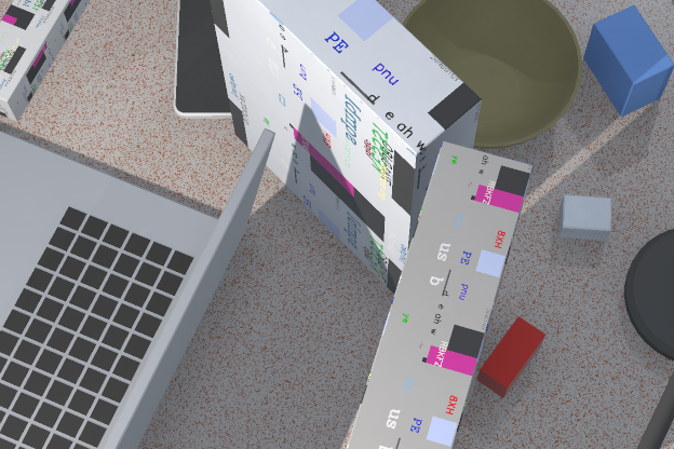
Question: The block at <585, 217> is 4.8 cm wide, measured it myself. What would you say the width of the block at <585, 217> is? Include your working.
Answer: Physical size = 4.8 cm (your figure)
No estimate is needed, so the answer is 4.8 cm.
